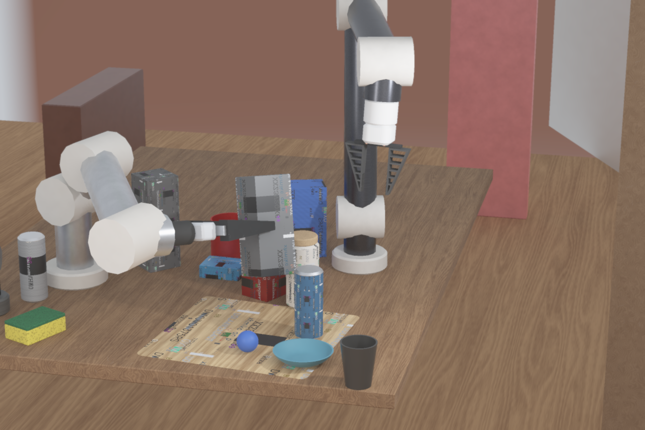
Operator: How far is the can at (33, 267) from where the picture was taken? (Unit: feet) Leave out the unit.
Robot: 9.5
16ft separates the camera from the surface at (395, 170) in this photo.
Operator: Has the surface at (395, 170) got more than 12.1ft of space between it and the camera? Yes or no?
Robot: yes
